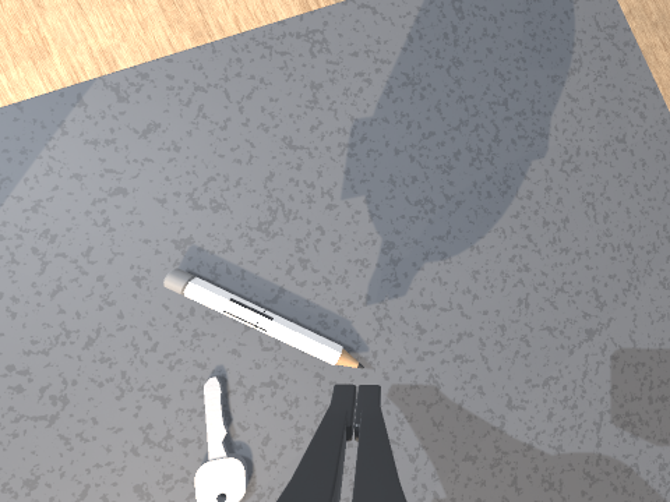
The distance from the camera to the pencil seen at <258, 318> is 0.14 metres.
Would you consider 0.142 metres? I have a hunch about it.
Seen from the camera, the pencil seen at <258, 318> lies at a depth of 0.14 metres.
